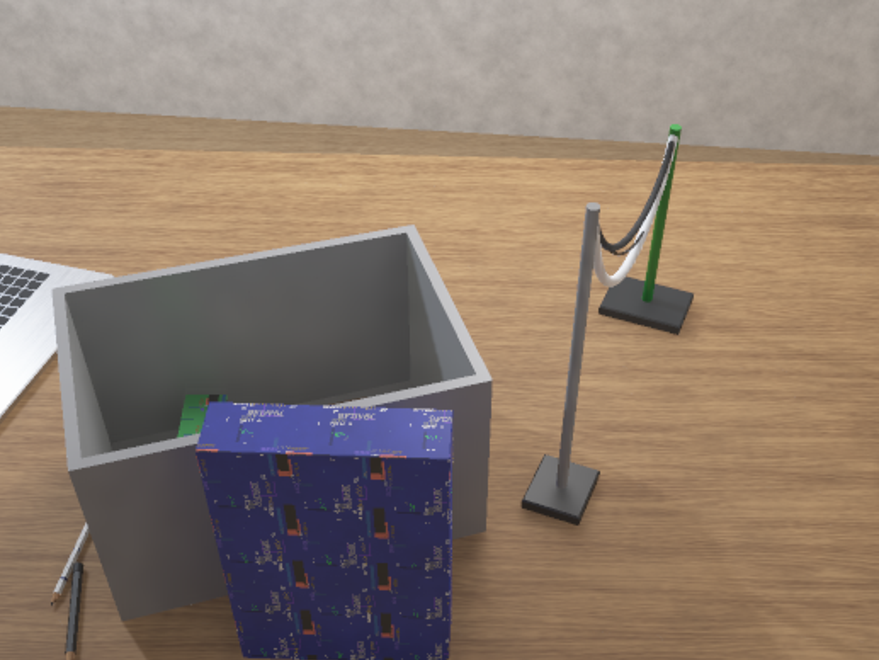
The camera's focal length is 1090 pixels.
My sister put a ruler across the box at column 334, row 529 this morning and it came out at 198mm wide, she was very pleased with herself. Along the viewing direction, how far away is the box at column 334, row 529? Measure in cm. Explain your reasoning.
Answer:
Actual size ≈ 19.8 cm (given)
Edge pixels: (215, 529), (451, 537)
Size in pixels = √((451 − 215)² + (537 − 529)²) = 236 px
Distance from the camera = focal length × actual size ÷ size in pixels = 1090 × 19.8 ÷ 236 = 91.4 cm
